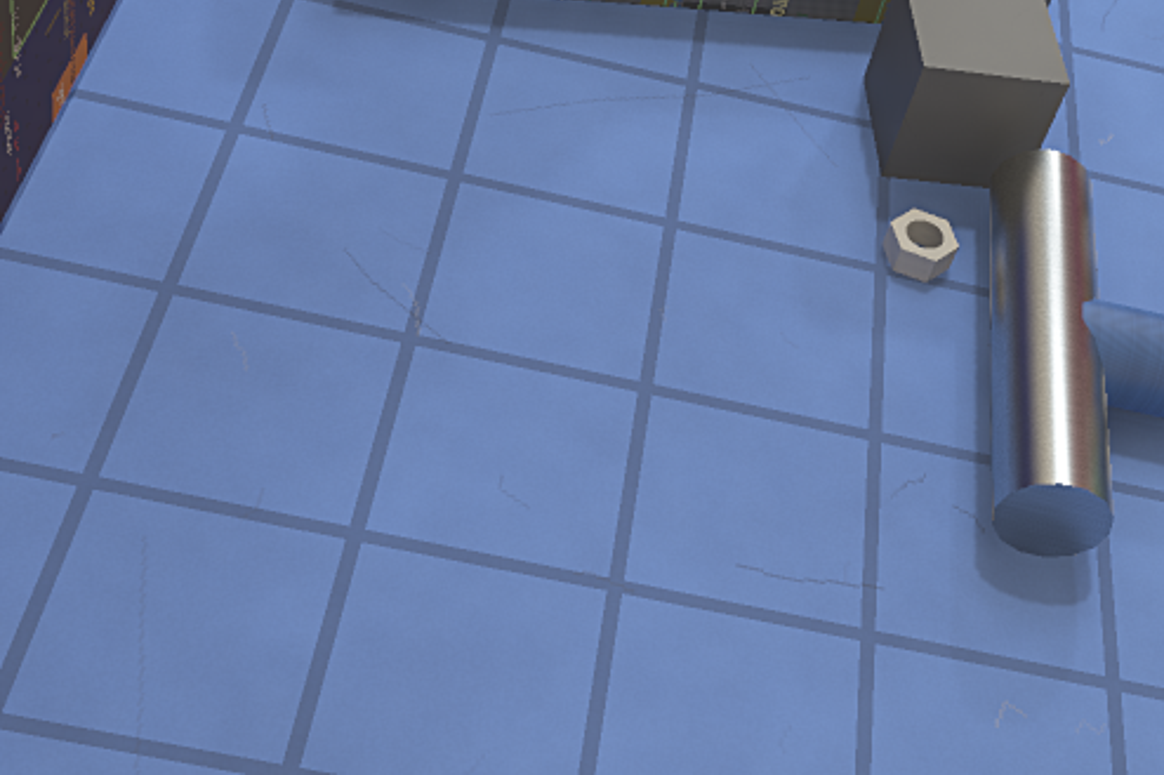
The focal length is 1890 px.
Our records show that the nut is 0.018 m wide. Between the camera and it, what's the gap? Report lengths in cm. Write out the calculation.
Actual size ~ 1.8 cm (as stated)
Endpoints: (887, 232), (952, 258)
Size in the image = sqrt((952 - 887)**2 + (258 - 232)**2) = 70 px
Depth = focal length * actual size / size in the image = 1890 * 1.8 / 70 = 48.6 cm
